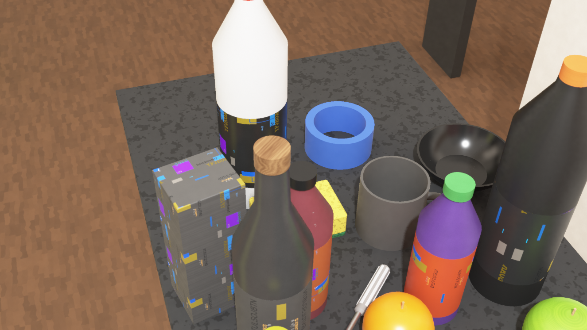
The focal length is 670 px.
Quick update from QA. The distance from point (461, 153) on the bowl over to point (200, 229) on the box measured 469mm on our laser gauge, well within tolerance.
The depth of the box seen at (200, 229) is 673mm.
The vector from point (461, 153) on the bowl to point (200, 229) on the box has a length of 469mm.
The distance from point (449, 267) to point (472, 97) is 2011mm.
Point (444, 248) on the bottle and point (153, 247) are 373mm apart.
